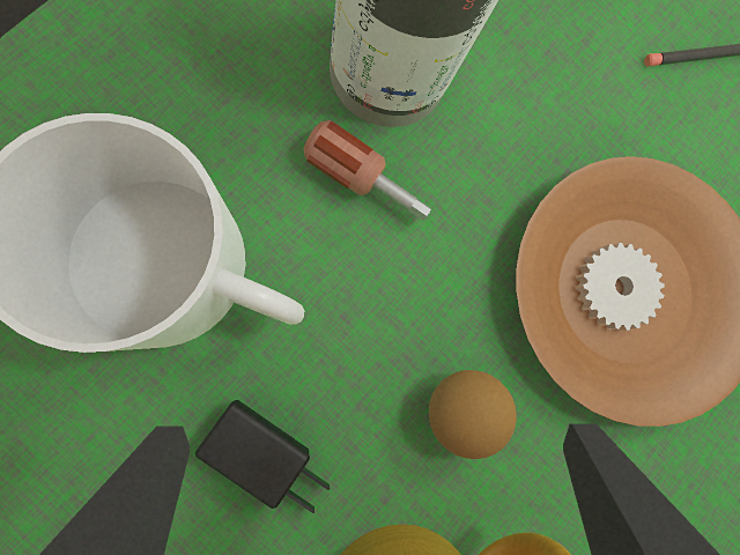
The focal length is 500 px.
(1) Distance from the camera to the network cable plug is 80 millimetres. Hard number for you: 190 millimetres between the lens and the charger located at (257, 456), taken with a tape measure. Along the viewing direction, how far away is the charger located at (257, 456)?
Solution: 190 millimetres from the camera.
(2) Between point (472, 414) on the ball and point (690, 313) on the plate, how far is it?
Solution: I get 127 millimetres.
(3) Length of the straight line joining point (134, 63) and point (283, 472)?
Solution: 182 millimetres
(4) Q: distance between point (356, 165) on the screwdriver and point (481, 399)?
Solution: I get 103 millimetres.
